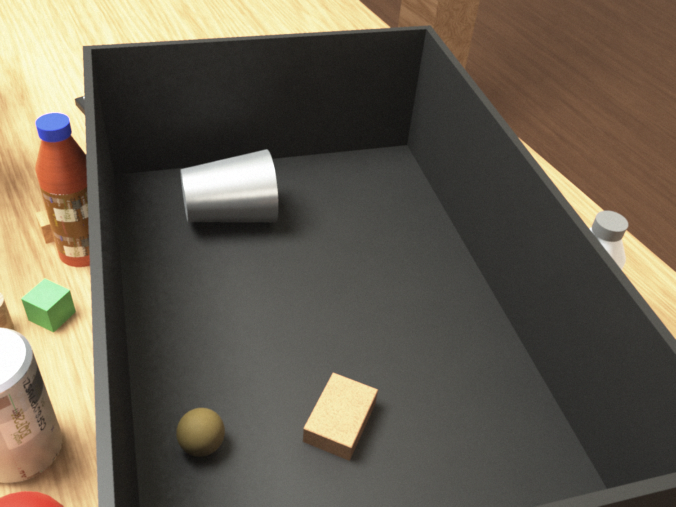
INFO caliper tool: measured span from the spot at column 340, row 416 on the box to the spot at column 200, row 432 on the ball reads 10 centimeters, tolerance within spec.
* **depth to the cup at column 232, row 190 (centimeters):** 63.7
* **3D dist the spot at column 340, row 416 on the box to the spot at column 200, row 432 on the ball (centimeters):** 10
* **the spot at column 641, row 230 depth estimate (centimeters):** 171.1
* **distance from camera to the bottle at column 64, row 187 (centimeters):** 57.1
